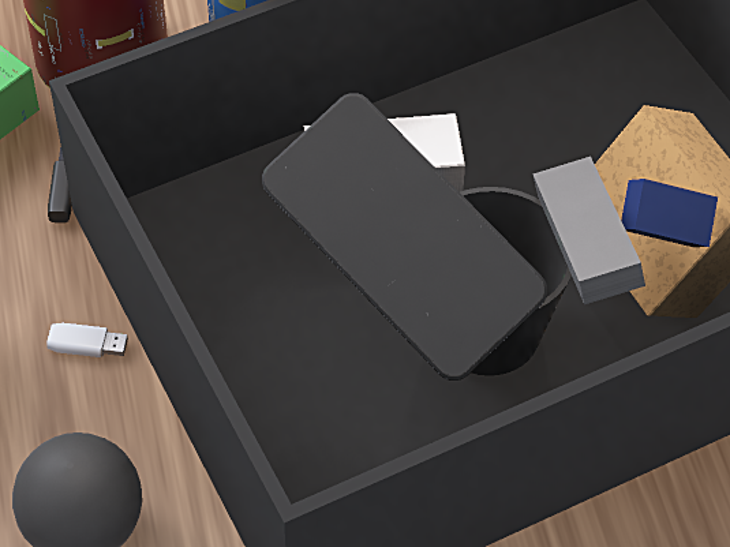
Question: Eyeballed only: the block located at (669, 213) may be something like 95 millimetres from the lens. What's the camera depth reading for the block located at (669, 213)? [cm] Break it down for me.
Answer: True size ≈ 2.8 cm
Edges: (662, 240), (675, 186)
Apparent size = sqrt((675 - 662)^2 + (240 - 186)^2) = 56 px
Focal length ≈ 1930 px
Distance from the camera = focal length * true size / apparent size = 1930 * 2.8 / 56 = 96.5 cm
